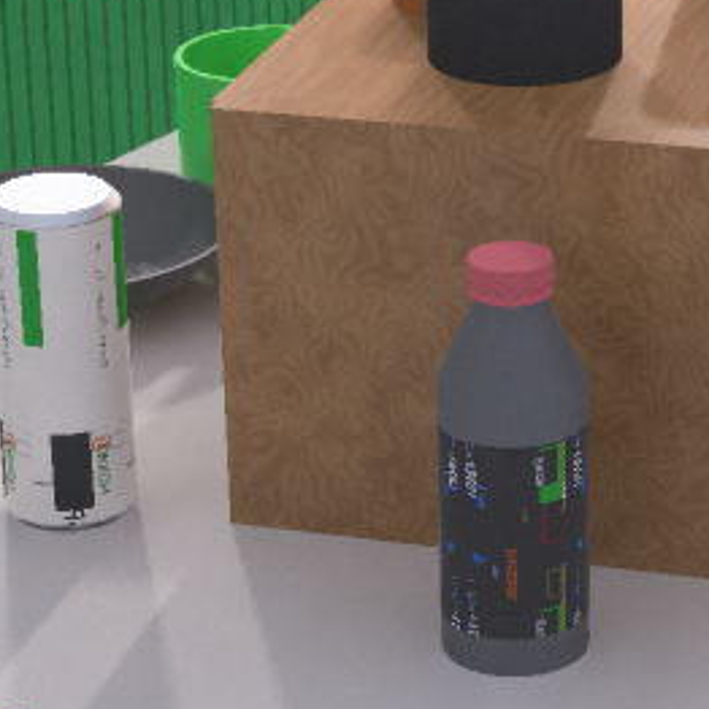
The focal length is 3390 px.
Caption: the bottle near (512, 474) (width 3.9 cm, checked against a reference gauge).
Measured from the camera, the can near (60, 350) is 94.7 cm away.
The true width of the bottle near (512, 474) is 3.9 cm.
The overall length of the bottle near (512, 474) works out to 11.4 cm.
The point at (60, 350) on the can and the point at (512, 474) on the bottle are 15.3 cm apart.
